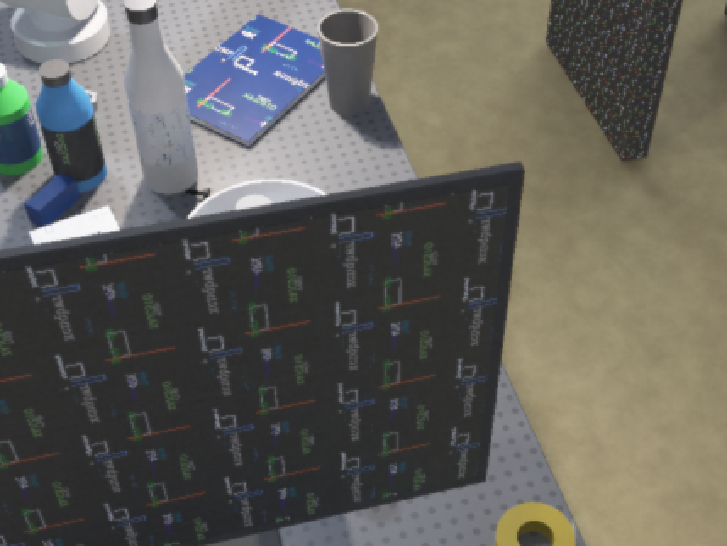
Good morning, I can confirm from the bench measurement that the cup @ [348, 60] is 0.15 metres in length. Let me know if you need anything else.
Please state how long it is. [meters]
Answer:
0.15
